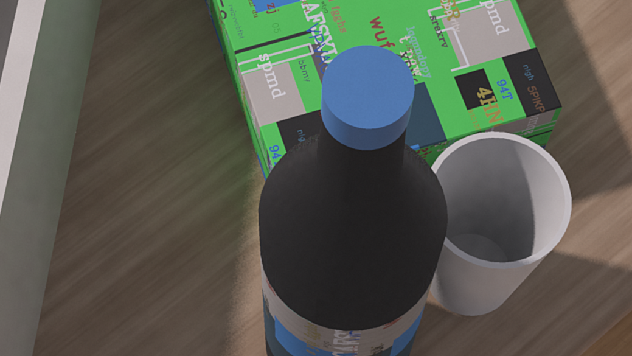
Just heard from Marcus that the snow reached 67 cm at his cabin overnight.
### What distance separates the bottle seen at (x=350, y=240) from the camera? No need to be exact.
51 cm

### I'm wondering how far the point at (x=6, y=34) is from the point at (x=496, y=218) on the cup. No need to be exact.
30 cm

